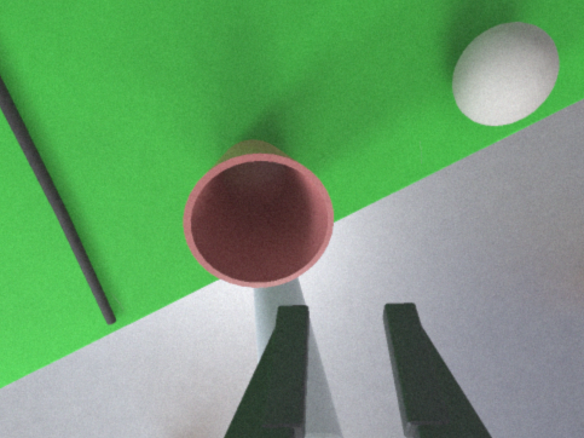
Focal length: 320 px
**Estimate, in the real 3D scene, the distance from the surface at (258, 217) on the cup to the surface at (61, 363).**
125.2 cm

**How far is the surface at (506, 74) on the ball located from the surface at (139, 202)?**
22.9 cm

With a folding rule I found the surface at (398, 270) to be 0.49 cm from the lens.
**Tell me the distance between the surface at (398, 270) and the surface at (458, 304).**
37.8 cm

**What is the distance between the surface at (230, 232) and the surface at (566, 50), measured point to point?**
26.5 cm

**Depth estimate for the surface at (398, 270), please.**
I think there's been a mix-up: it looks like 116.8 cm, not 0.49 cm.

